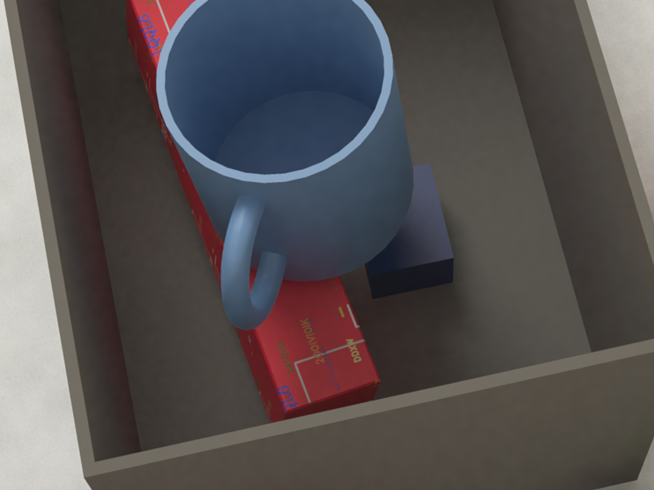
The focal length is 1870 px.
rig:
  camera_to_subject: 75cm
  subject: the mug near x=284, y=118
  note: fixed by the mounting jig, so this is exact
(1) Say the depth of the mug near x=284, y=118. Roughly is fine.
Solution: 75cm
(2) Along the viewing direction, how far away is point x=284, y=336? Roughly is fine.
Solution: ~73cm
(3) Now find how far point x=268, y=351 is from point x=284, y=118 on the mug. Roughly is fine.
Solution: ~10cm
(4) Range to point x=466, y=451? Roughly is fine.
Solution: ~67cm
